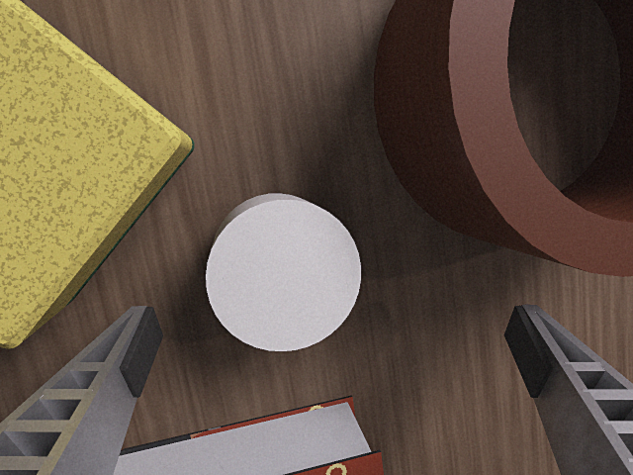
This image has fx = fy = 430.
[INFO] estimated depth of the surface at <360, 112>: 13.2 centimeters
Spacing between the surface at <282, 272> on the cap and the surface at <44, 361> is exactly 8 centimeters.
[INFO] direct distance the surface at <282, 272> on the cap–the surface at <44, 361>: 8 centimeters
